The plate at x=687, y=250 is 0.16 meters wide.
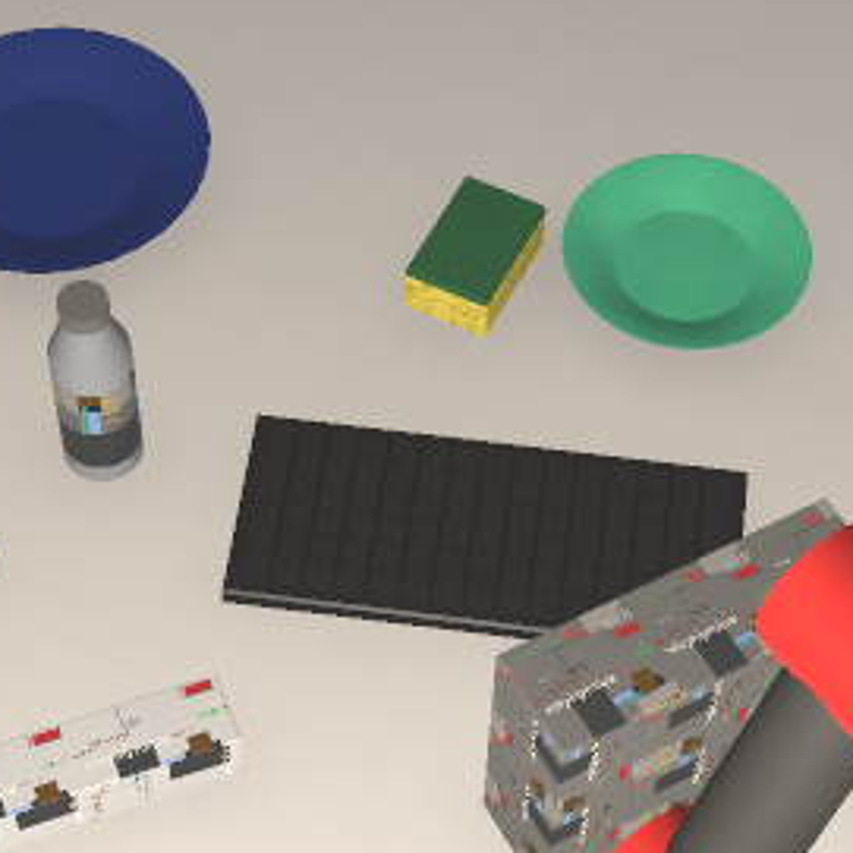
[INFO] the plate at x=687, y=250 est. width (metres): 0.16
